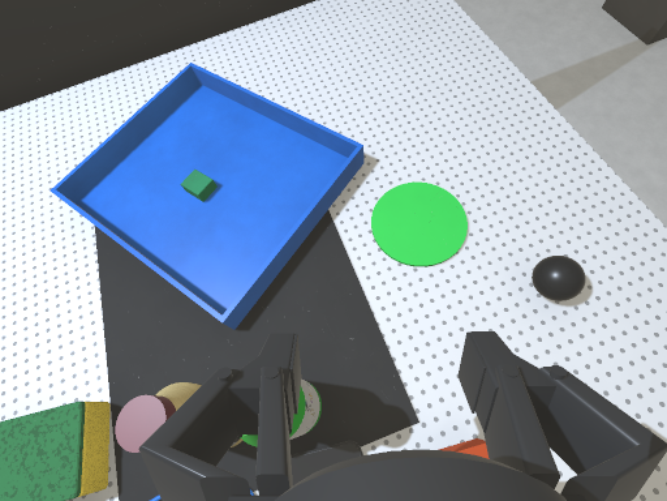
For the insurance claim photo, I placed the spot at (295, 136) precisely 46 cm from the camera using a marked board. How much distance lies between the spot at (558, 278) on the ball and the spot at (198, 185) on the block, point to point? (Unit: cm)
Approx. 38.8 centimetres
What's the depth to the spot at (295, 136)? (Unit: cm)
46 centimetres
